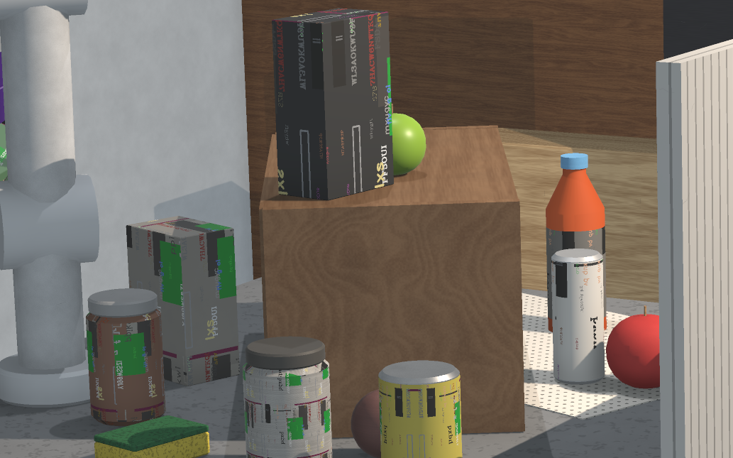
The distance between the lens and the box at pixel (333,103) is 2.79 meters.
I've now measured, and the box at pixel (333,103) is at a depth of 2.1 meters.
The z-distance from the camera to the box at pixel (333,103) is 2.1 meters.
